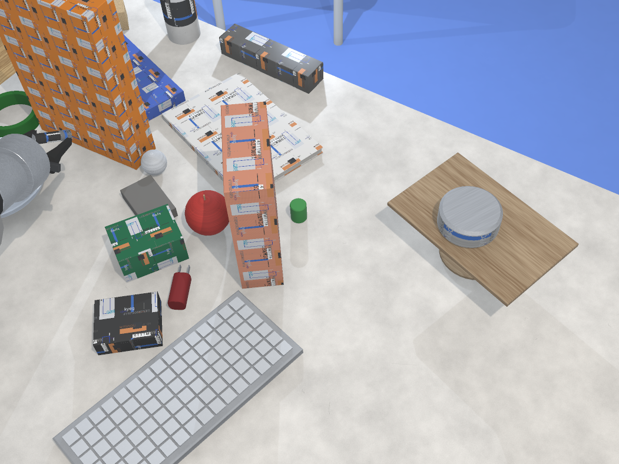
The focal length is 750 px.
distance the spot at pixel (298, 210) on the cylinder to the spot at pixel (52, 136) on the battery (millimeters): 354
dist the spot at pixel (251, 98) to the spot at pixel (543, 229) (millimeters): 536
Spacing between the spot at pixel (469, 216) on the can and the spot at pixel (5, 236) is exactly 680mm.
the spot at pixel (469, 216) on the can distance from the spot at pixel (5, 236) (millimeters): 680
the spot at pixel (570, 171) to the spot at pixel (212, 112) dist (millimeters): 1142
